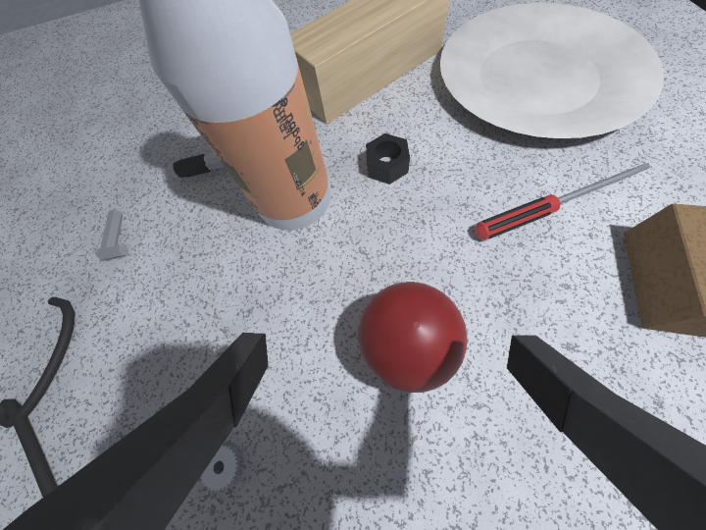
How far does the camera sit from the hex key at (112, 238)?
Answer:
The hex key at (112, 238) sits about 22.1 cm away.
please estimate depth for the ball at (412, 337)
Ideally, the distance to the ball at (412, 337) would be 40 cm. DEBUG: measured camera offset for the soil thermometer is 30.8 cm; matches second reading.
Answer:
Approximately 12.2 cm.
